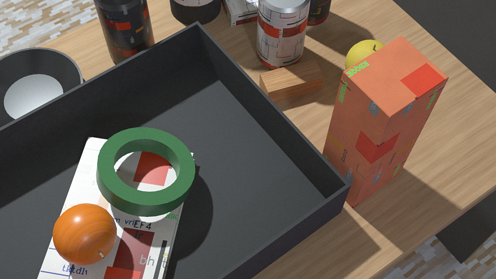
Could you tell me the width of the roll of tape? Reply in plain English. For the roll of tape, the width is 11 centimetres.
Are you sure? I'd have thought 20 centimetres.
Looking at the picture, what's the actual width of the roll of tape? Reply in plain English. Width-wise, the roll of tape comes in at 11 centimetres.
